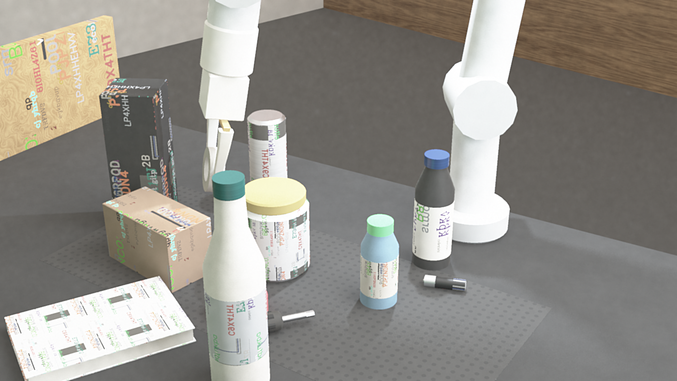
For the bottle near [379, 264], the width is 0.04 m.
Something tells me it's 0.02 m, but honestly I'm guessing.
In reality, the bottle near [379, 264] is 0.04 m wide.
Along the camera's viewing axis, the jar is 1.01 m out.
